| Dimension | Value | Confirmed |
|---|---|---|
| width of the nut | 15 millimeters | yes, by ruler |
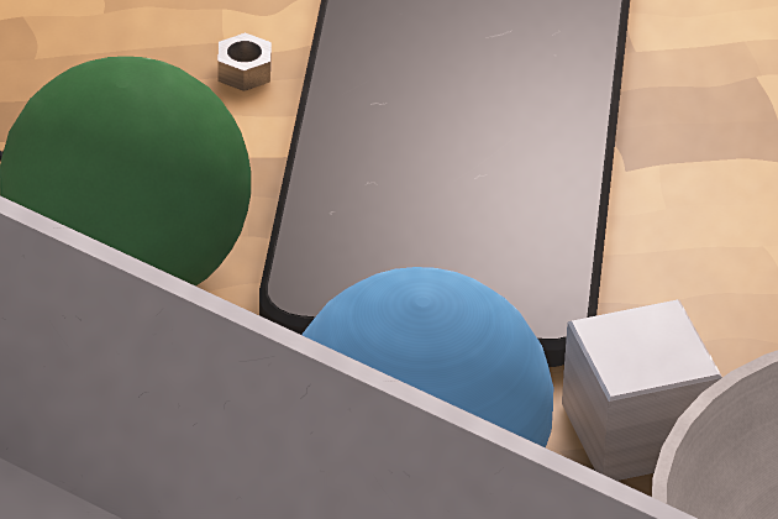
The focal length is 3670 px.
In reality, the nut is 15 millimeters wide.
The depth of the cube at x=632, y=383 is 951 millimeters.
